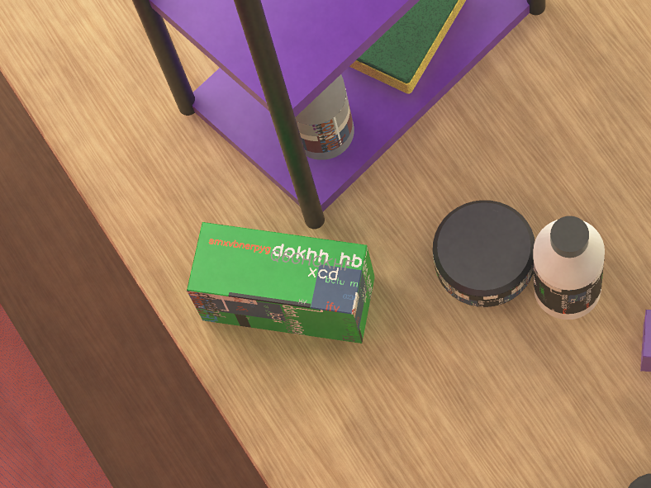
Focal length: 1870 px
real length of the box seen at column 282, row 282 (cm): 15
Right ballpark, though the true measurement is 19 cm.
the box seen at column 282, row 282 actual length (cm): 19
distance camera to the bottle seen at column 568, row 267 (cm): 192
